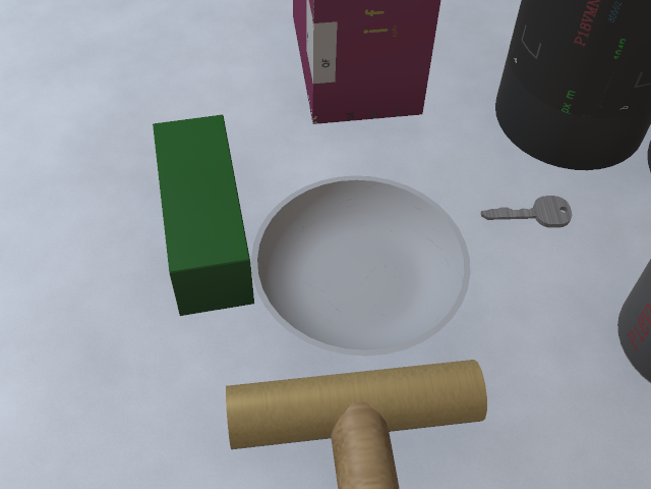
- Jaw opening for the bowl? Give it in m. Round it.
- 0.1 m
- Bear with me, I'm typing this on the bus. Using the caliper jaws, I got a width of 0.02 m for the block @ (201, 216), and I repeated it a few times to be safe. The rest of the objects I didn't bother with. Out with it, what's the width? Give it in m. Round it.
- 0.02 m
